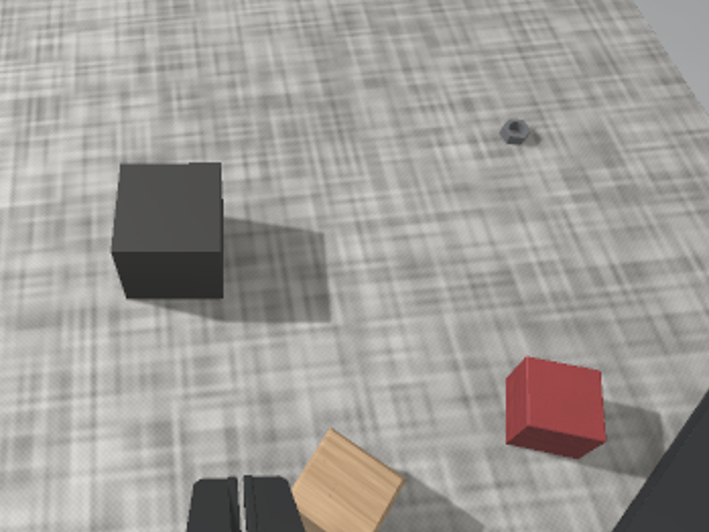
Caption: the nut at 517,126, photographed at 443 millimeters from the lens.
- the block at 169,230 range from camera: 321 millimeters
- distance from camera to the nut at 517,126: 443 millimeters
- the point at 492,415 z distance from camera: 359 millimeters
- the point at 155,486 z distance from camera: 317 millimeters
